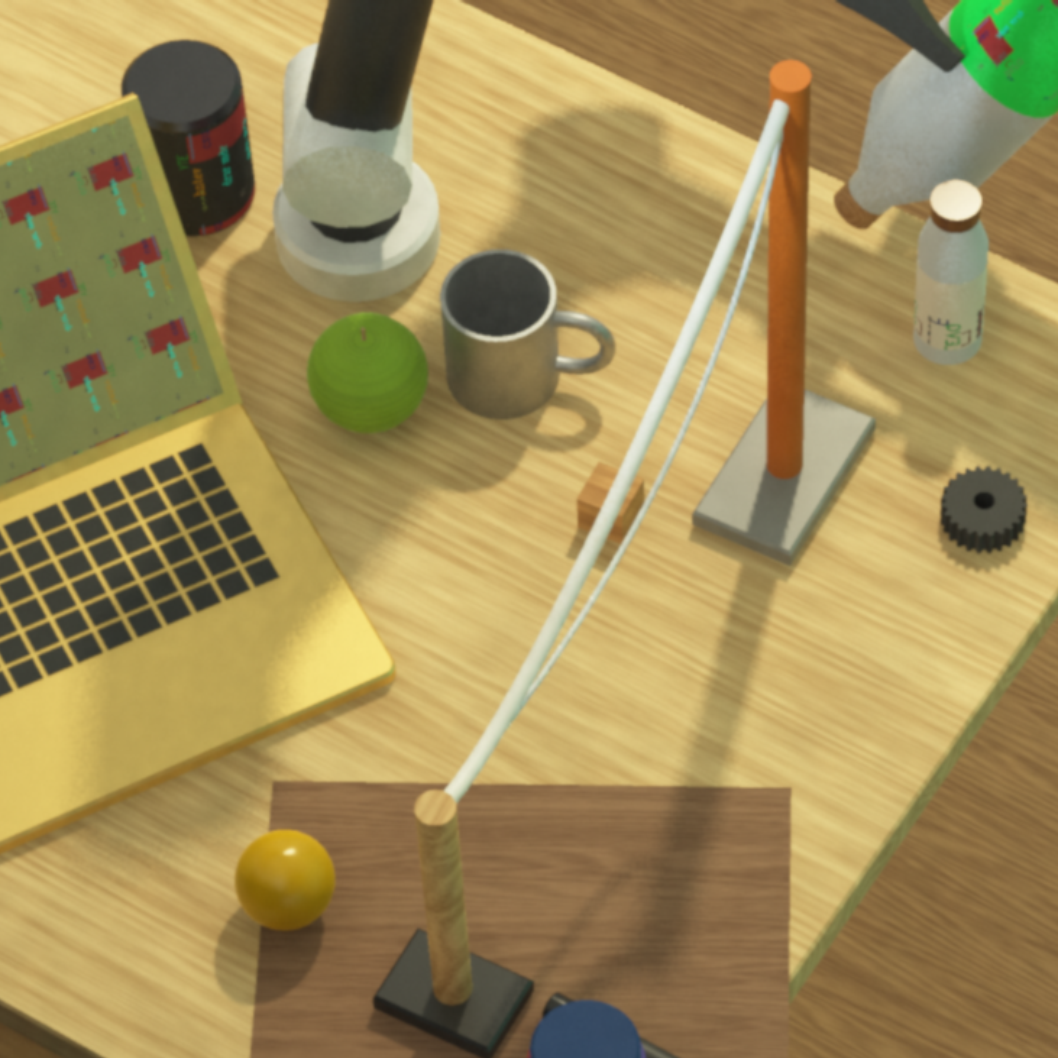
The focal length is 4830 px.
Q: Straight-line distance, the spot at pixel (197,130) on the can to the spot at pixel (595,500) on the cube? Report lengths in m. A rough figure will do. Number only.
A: 0.3
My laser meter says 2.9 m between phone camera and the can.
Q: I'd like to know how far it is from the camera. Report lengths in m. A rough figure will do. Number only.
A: 2.9
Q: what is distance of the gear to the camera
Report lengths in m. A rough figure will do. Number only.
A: 2.9
